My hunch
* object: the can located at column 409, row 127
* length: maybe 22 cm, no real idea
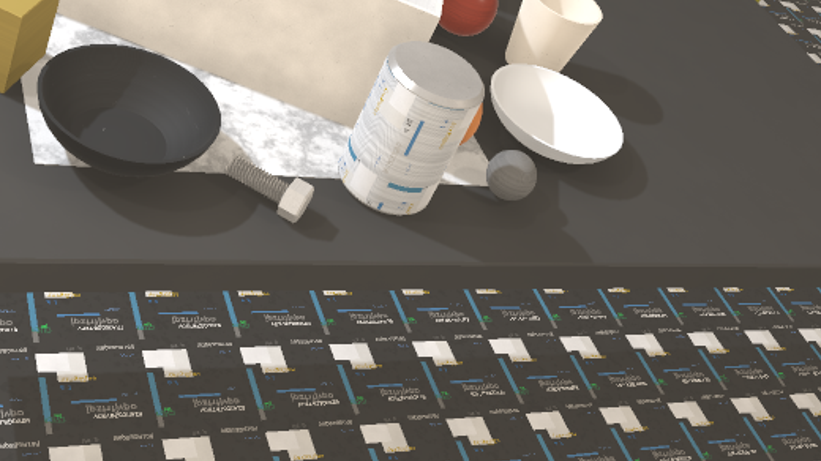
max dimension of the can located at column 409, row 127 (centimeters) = 12.6
